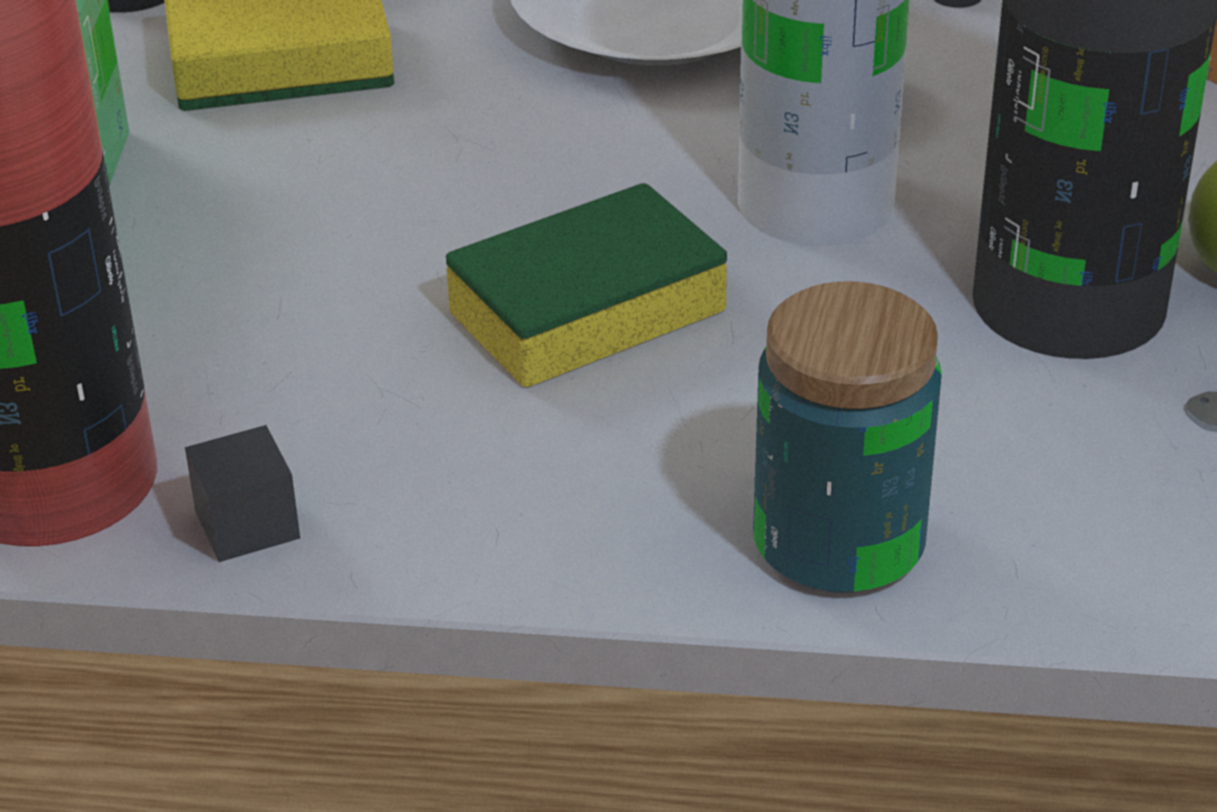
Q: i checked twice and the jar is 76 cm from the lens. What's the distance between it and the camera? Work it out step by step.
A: Depth = 76.0 cm (as stated)
No estimate is needed, so the answer is 76.0 cm.
